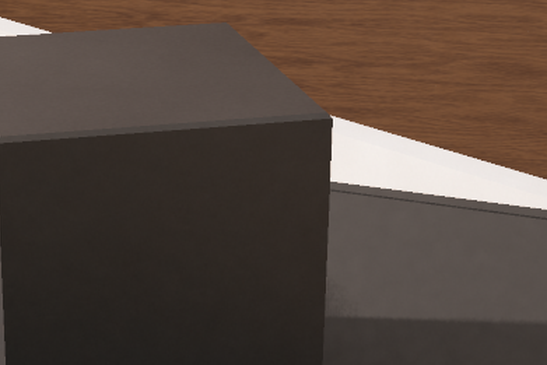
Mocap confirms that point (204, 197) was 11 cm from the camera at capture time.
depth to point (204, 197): 11 cm
